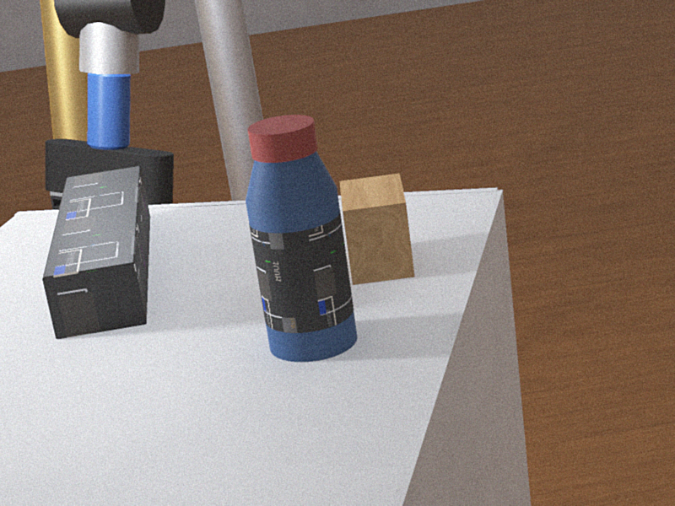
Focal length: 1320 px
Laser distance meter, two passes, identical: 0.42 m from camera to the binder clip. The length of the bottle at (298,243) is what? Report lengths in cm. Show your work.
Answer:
Depth ≈ 60.3 cm
Edge pixels: (280, 116), (315, 360)
Apparent size = √((315 − 280)² + (360 − 116)²) = 246 px
Actual size = depth × apparent size / focal length = 60.3 × 246 / 1320 = 11.2 cm
